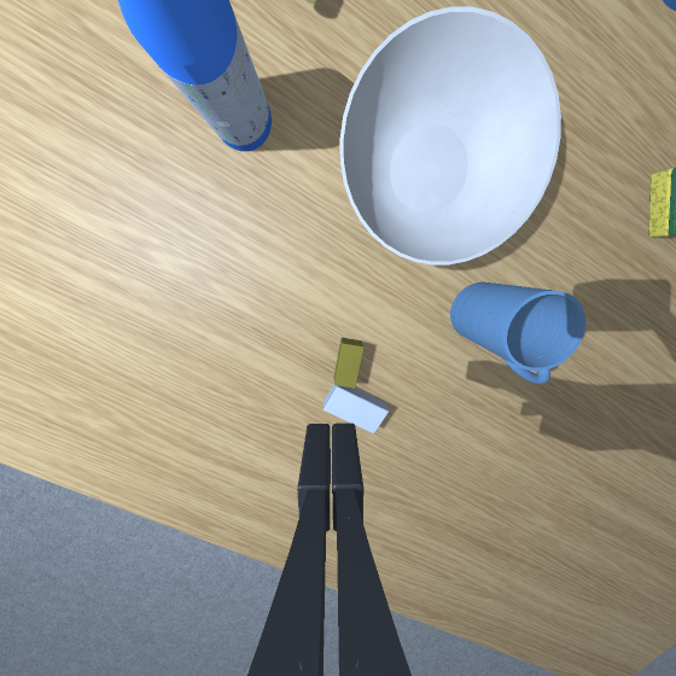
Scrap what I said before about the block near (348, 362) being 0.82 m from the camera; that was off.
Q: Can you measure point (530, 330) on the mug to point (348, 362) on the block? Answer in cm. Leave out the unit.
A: 19.3
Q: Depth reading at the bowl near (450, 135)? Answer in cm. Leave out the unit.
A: 26.7
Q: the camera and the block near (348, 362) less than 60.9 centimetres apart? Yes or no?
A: yes
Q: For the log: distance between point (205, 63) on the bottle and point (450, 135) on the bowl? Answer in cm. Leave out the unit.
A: 22.4
